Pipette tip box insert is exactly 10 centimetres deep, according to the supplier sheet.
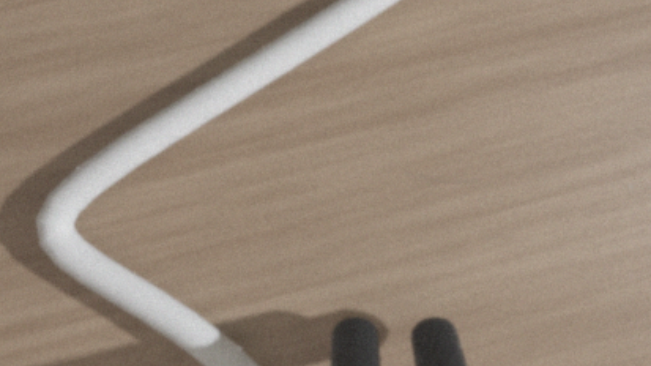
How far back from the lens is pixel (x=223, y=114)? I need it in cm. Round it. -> ~13 centimetres
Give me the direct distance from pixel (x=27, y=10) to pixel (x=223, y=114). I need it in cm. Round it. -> ~5 centimetres
